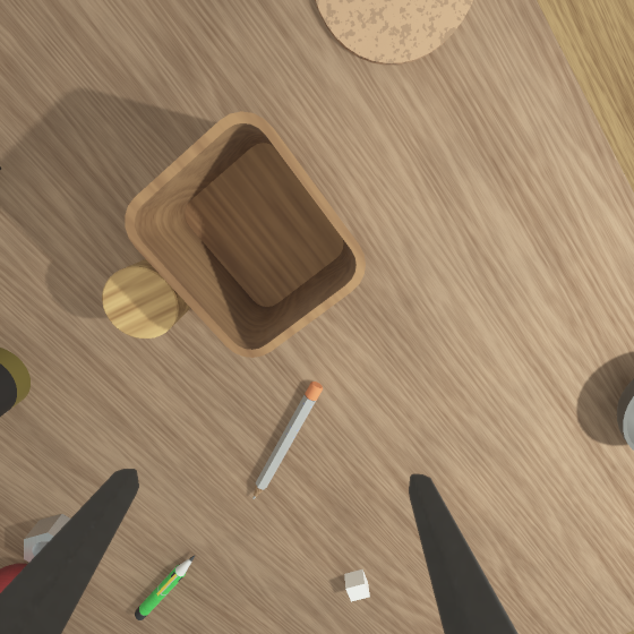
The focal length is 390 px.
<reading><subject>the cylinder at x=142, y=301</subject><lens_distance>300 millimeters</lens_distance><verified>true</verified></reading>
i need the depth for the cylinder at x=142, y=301 300 millimeters
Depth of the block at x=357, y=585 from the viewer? About 441 millimeters
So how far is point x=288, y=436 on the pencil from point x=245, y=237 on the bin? About 195 millimeters
